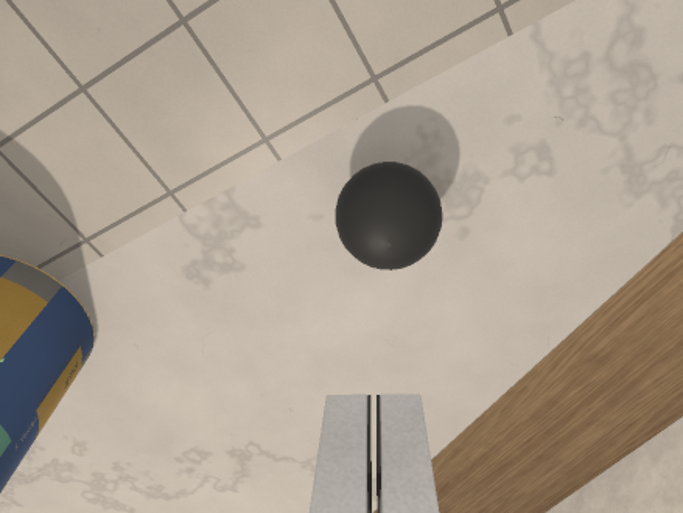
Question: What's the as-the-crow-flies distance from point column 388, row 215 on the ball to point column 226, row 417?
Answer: around 175 millimeters

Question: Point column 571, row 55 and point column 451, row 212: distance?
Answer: around 71 millimeters

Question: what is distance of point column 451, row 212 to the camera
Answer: around 228 millimeters

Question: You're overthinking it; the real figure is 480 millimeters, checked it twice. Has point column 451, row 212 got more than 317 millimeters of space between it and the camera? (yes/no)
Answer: yes

